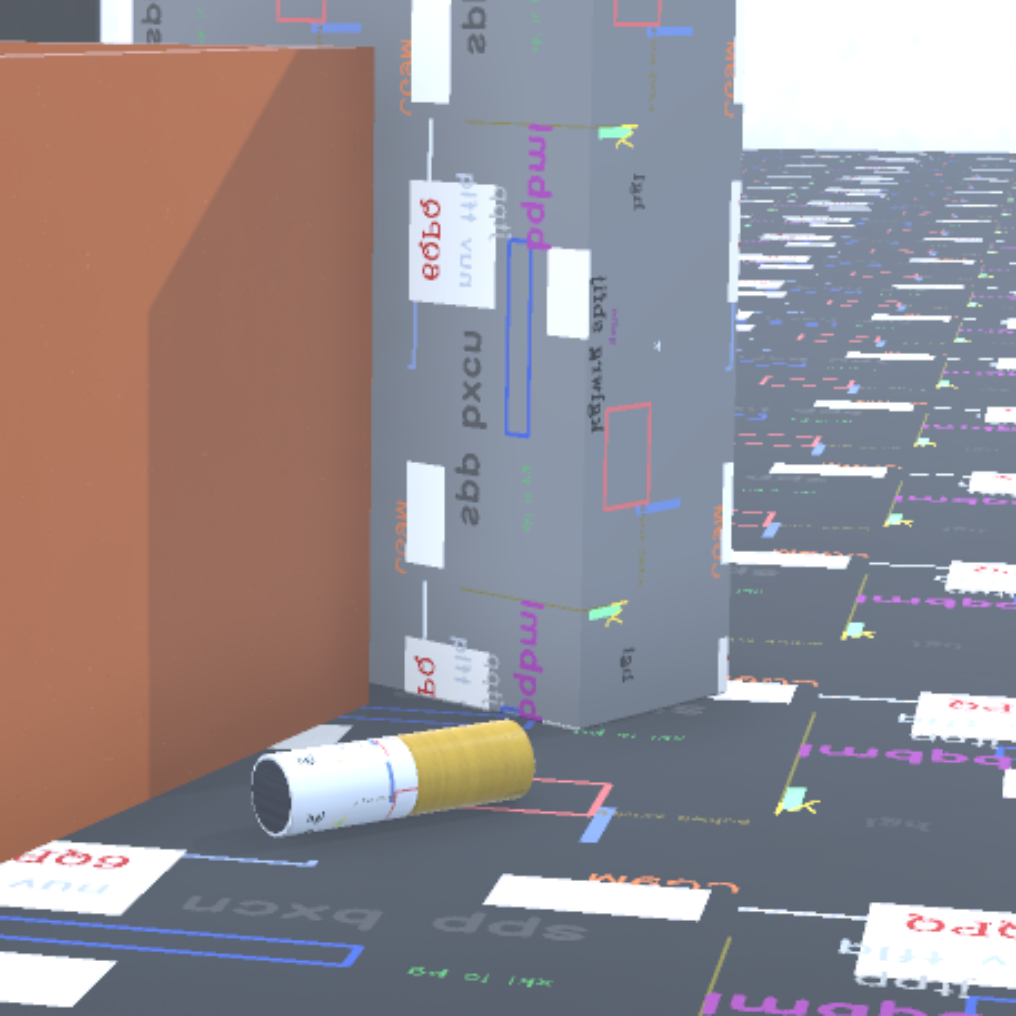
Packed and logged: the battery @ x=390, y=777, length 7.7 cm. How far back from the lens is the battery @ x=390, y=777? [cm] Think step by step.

True size ~ 7.7 cm (given)
Edge pixels: (251, 798), (533, 757)
Size in pixels = sqrt((533 - 251)**2 + (798 - 757)**2) = 285 px
Focal length ~ 3050 px
Depth = focal length * true size / size in pixels = 3050 * 7.7 / 285 = 82.4 cm
